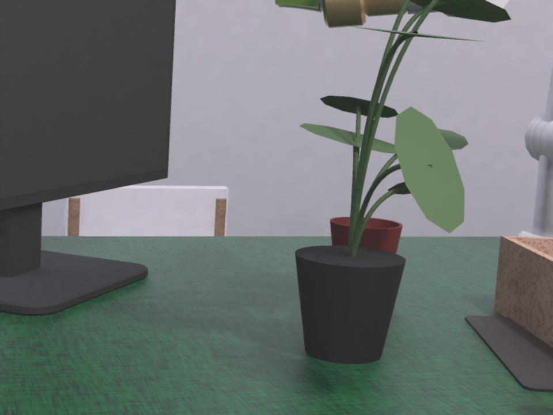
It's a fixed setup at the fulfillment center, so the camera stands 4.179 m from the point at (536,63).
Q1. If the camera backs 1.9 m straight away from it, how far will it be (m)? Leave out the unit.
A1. 6.079

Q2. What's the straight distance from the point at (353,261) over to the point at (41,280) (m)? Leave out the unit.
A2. 0.339

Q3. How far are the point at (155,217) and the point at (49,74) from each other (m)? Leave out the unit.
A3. 1.576

